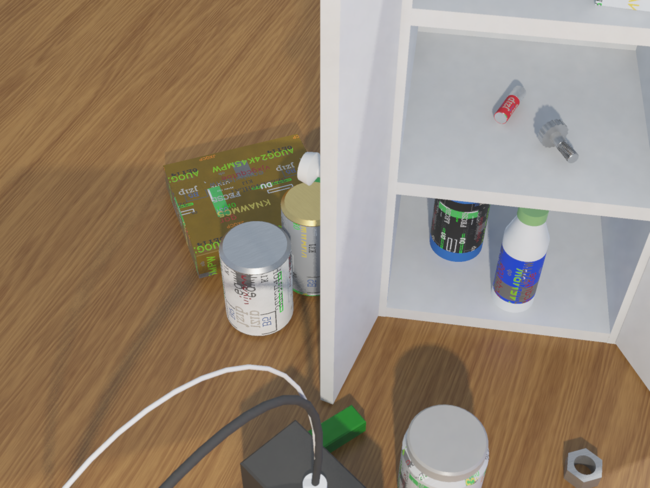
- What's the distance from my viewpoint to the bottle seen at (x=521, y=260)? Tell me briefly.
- 92 cm from the camera.
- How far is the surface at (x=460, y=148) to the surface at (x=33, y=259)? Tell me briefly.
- About 52 cm apart.
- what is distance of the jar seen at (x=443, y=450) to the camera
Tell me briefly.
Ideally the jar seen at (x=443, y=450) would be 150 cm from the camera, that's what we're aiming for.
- 78 cm.
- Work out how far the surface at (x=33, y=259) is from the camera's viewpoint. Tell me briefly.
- The depth is 106 cm.
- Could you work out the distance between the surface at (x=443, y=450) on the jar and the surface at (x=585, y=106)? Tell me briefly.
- It's about 39 cm.
